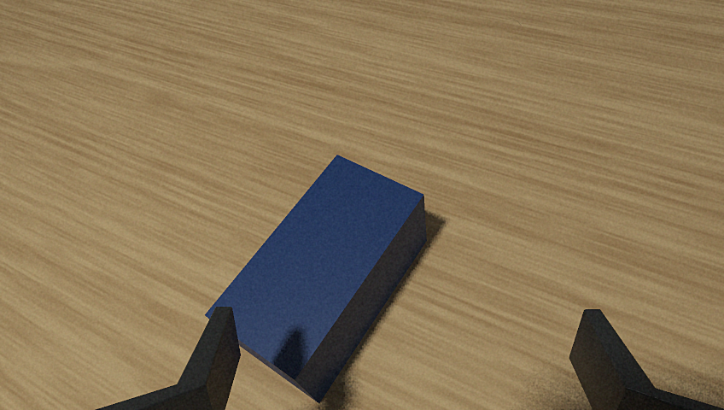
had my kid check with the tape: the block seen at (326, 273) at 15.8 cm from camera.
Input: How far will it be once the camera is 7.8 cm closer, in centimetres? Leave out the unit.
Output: 8
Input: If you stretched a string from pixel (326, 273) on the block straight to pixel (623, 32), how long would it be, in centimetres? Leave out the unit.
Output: 19.9
